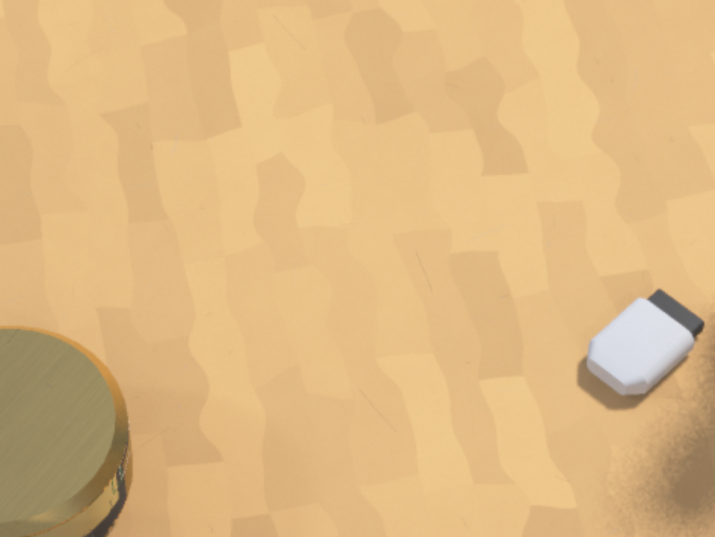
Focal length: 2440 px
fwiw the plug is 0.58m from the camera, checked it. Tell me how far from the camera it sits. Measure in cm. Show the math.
Distance from the camera: about 58.0 cm (given)
There's nothing to calculate: the depth is 58.0 cm.
